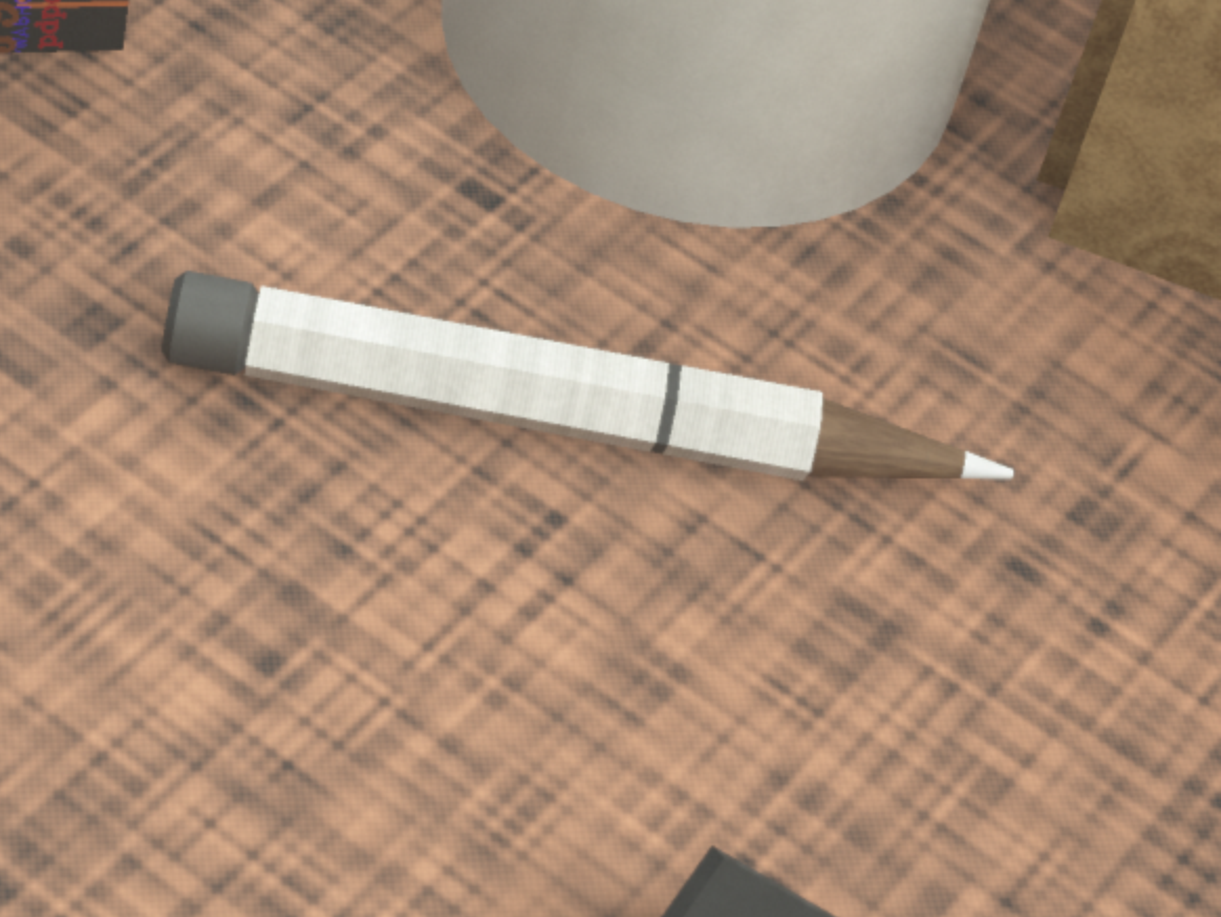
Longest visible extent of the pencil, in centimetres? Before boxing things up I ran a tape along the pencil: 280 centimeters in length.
It looks closer to 8.8 centimeters, so I'd double-check that 280 centimeters.

